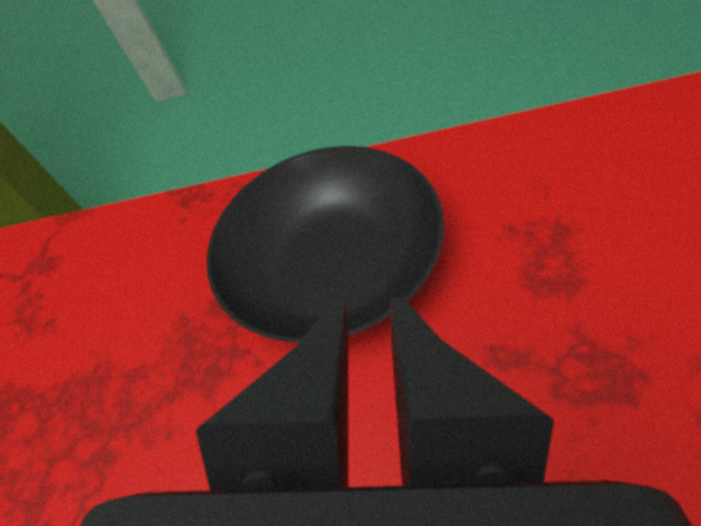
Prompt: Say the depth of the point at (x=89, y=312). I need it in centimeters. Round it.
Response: 41 centimetres

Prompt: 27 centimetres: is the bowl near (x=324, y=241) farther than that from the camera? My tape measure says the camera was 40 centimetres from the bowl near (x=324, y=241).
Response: Yes

